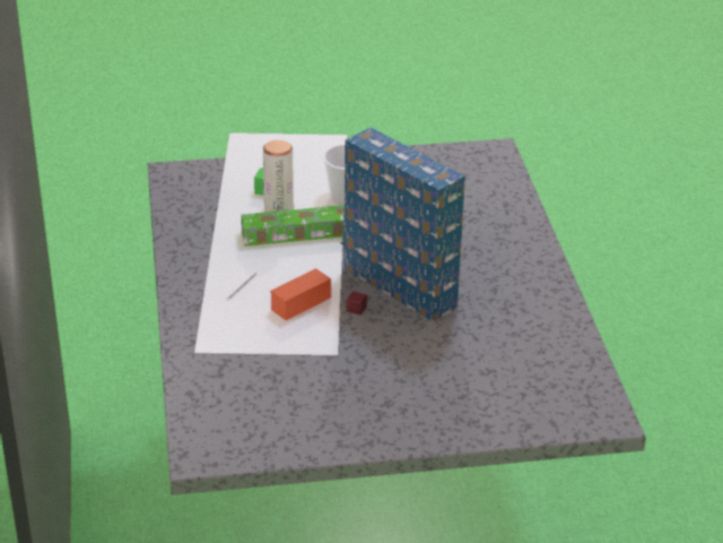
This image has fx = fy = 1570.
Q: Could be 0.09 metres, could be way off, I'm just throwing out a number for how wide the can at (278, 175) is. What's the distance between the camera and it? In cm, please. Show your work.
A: Actual size ≈ 5.1 cm
Opposite edges: (263, 175), (293, 175)
Apparent size = 293 − 263 = 30 px
Depth = focal length × actual size / apparent size = 1570 × 5.1 / 30 = 266.9 cm
